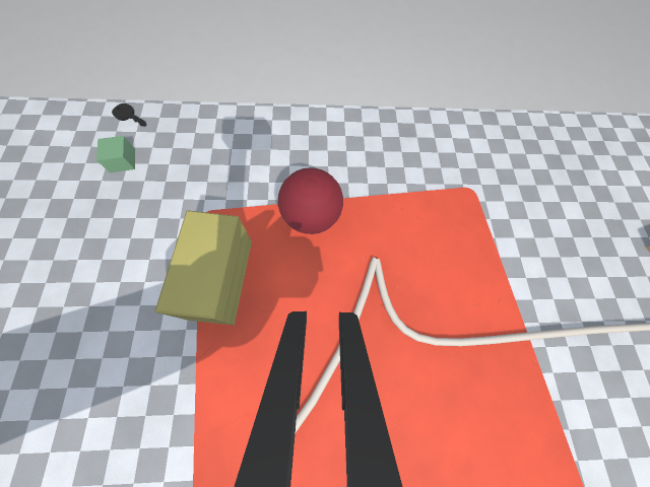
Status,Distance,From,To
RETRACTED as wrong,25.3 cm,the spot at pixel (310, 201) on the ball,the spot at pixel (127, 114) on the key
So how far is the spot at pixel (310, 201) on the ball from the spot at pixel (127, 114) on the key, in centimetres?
24.1
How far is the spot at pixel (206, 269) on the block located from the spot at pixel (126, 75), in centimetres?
185.7
